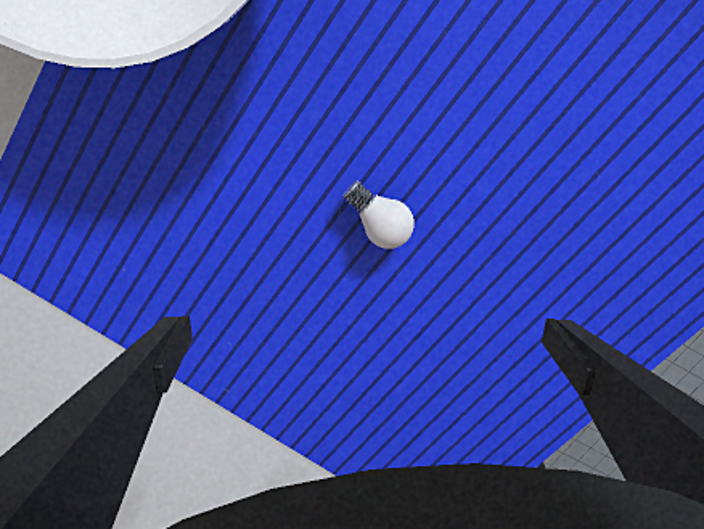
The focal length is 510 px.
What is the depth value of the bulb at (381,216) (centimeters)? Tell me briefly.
Maybe 24.3 centimeters.
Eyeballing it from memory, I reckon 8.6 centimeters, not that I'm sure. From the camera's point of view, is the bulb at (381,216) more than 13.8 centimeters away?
Yes.
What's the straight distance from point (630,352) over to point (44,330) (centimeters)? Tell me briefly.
Somewhere around 34.2 centimeters.
